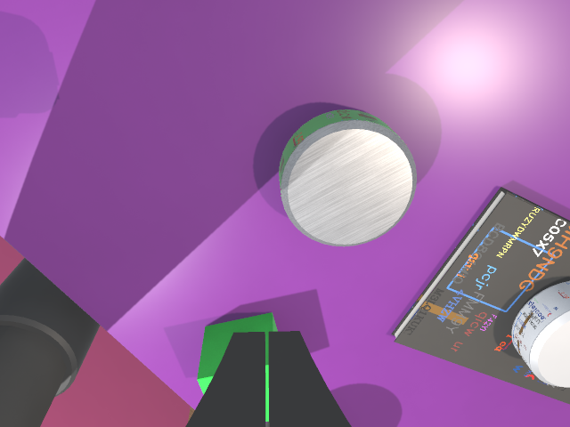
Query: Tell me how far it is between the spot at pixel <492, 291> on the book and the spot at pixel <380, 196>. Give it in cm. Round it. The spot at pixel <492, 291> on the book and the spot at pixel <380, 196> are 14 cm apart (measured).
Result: I get 14 cm.
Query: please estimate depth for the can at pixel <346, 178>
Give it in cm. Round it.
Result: Depth: 26 cm.
